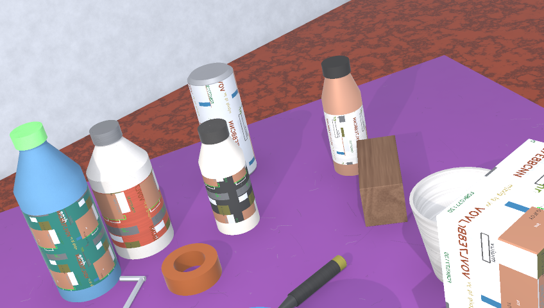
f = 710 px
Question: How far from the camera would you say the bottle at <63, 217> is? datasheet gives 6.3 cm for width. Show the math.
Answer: Actual span = 6.3 cm (your figure)
Endpoints: (28, 225), (91, 196)
Span in the image = sqrt((91 - 28)^2 + (225 - 196)^2) = 69 px
Depth = focal length * actual span / span in the image = 710 * 6.3 / 69 = 64.8 cm
